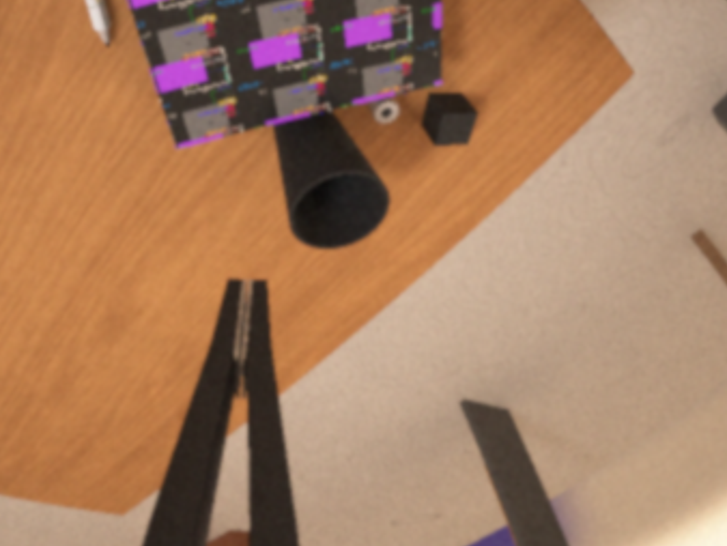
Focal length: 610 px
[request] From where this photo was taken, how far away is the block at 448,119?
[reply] 498 millimetres
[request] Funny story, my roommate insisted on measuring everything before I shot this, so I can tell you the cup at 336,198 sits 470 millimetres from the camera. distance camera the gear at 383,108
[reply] 476 millimetres
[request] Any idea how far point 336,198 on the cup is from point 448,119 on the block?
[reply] 116 millimetres
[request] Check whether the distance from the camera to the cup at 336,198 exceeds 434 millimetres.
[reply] yes
